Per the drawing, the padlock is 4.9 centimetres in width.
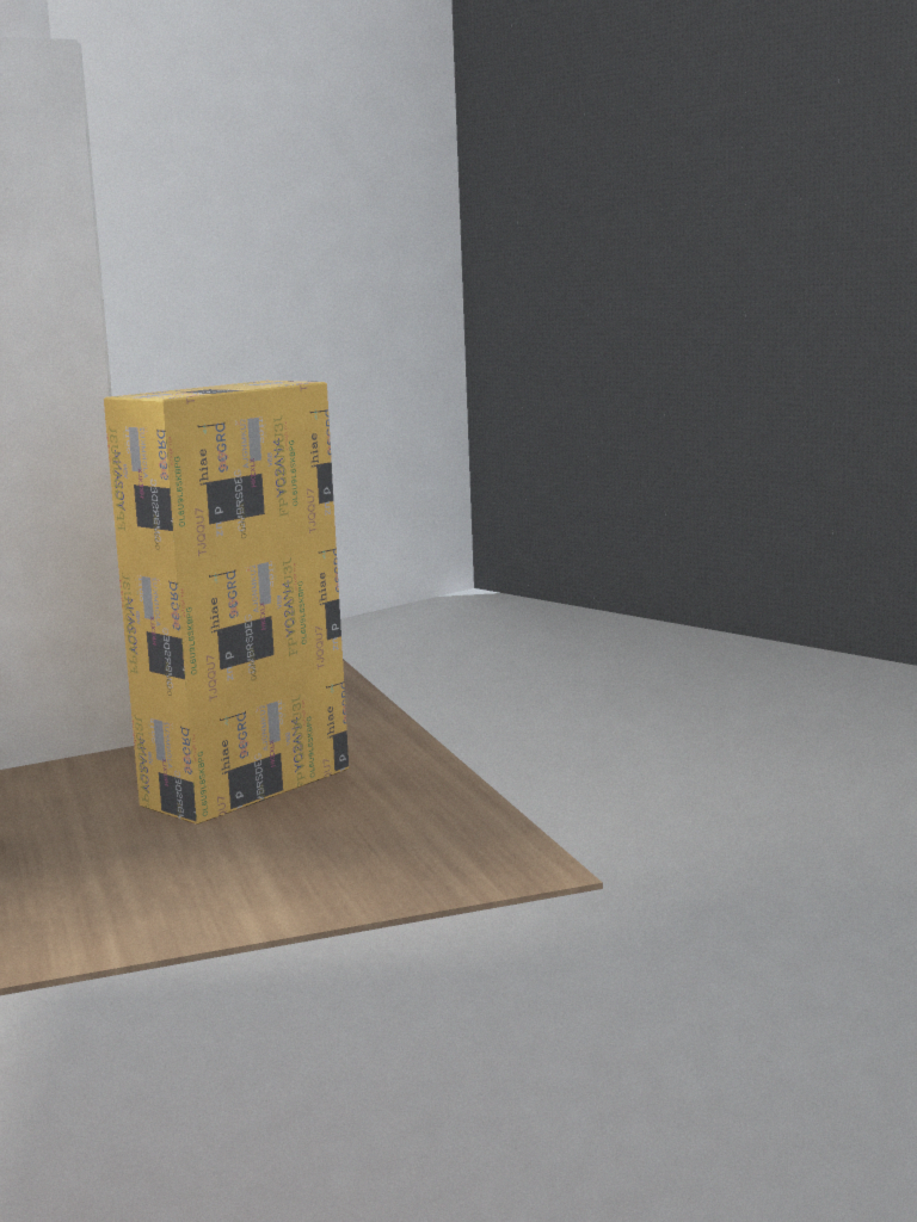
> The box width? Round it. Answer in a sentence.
I'd put it at 10 centimetres.
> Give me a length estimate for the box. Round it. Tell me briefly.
Estimated 18 centimetres.
